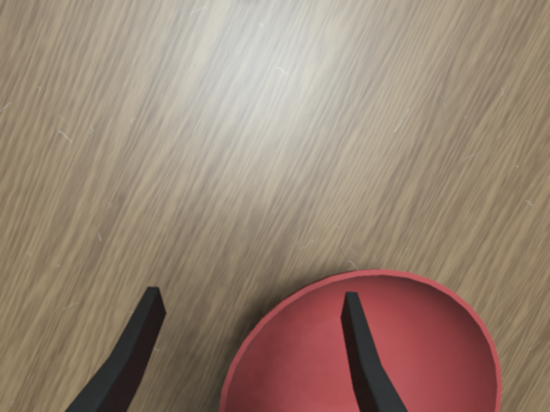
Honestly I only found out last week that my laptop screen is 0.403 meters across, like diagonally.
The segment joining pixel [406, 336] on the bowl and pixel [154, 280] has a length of 0.173 meters.
